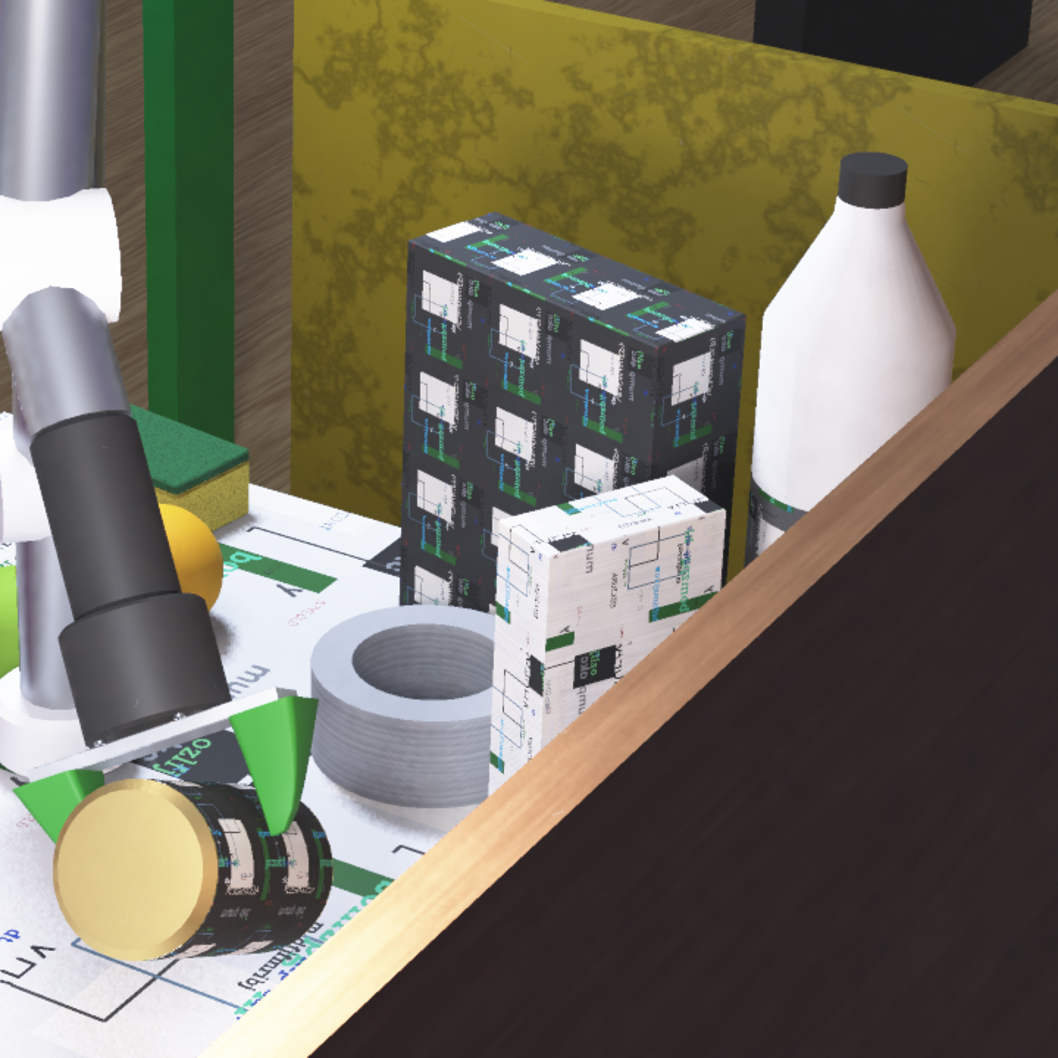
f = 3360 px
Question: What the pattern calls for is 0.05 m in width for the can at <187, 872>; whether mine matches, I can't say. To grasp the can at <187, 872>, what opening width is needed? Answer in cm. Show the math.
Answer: Depth ≈ 122.9 cm
Endpoints: (193, 782), (193, 957)
Span in the image = 957 - 782 = 175 px
Actual span = depth * span in the image / focal length = 122.9 * 175 / 3360 = 6.4 cm
